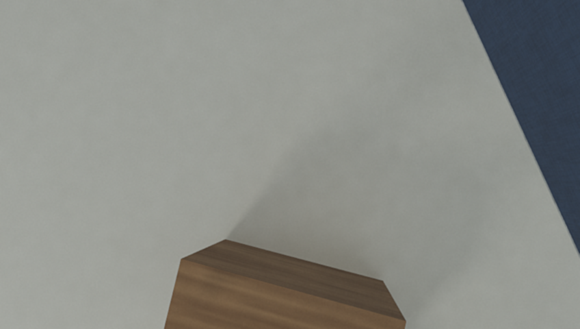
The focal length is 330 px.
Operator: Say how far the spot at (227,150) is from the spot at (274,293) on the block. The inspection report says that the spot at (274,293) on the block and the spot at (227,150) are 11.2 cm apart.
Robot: 11.2 cm
